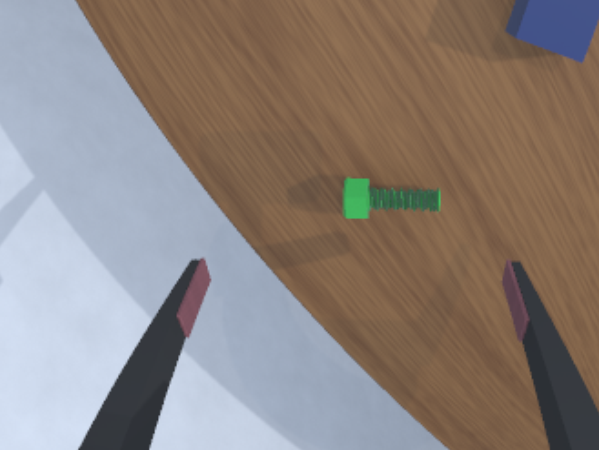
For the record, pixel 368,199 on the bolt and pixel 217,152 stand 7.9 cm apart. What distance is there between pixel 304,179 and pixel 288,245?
about 4.1 cm

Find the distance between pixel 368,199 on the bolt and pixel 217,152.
7.9 cm

